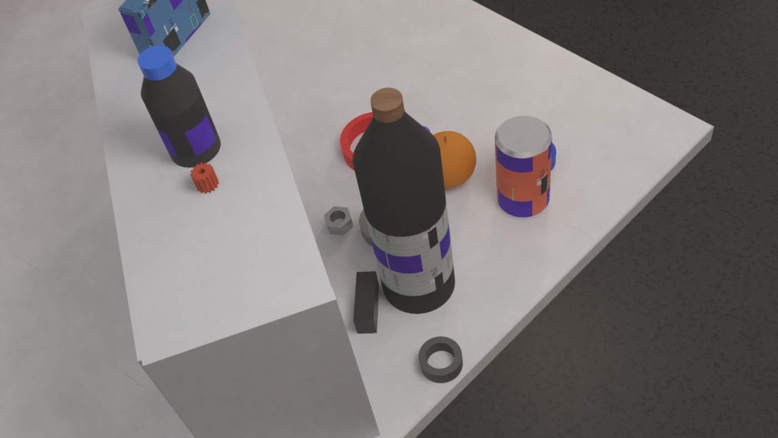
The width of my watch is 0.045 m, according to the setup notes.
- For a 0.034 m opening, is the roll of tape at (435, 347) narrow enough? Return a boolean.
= false
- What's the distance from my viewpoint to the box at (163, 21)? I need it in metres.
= 0.885
